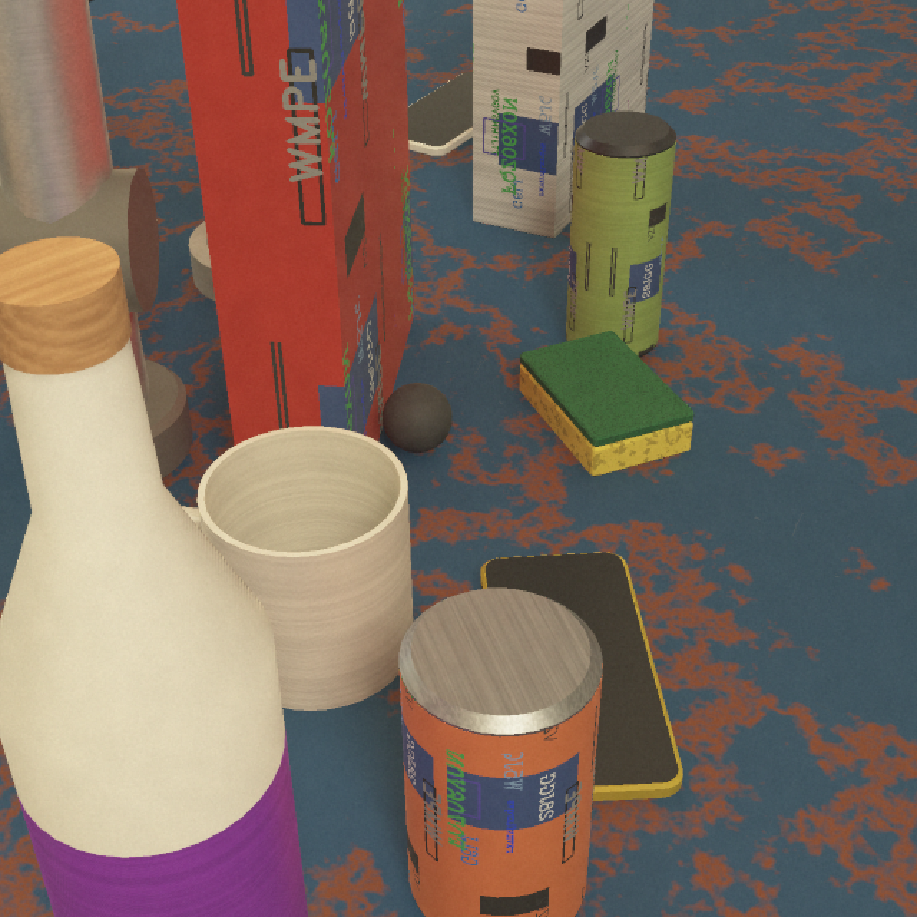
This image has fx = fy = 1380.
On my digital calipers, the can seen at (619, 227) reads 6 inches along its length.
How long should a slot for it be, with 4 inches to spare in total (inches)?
10 inches
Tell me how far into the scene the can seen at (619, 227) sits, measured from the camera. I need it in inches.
about 37.3 inches
